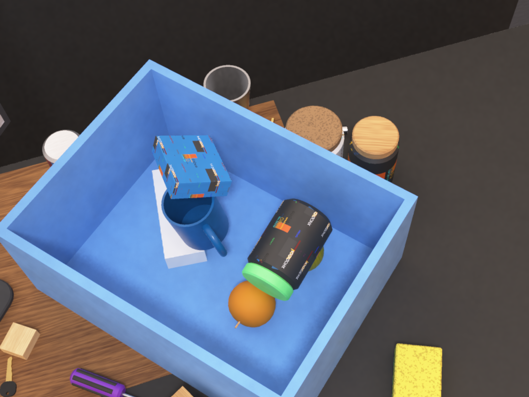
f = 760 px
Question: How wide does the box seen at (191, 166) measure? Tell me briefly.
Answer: Looks like 80 mm.

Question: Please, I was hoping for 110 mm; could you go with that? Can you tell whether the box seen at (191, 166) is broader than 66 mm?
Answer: Yes

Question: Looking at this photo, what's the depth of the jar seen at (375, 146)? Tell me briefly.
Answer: 1010 mm, roughly.

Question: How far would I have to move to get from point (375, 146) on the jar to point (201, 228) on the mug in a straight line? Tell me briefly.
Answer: The distance is about 255 mm.

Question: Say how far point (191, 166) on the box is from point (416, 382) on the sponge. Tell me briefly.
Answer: Close to 386 mm.

